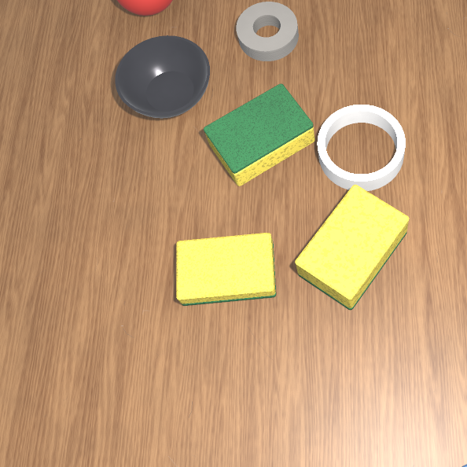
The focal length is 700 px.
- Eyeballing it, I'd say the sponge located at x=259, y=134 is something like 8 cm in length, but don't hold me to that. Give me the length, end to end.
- Approx. 10.2 cm.
